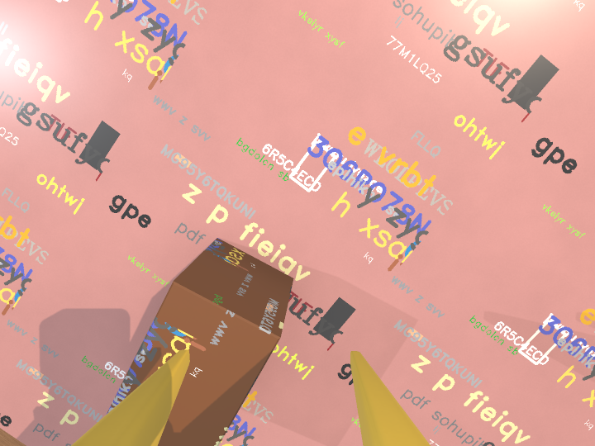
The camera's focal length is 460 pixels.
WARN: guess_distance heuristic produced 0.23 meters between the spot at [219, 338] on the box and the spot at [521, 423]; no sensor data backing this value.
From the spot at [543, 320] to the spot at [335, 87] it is 0.19 meters.
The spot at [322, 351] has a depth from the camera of 0.29 meters.
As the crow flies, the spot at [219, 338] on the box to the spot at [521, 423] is 0.21 meters.
